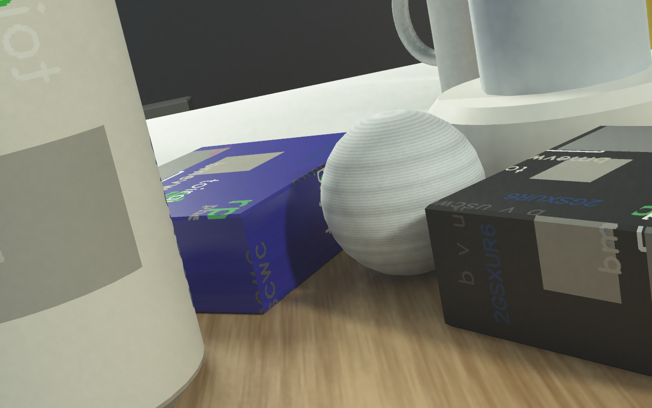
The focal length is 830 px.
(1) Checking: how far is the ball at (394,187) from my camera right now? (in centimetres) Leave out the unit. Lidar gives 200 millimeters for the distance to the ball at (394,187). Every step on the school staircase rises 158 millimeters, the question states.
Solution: 20
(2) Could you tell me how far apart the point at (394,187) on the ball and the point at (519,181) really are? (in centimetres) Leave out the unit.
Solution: 3.1
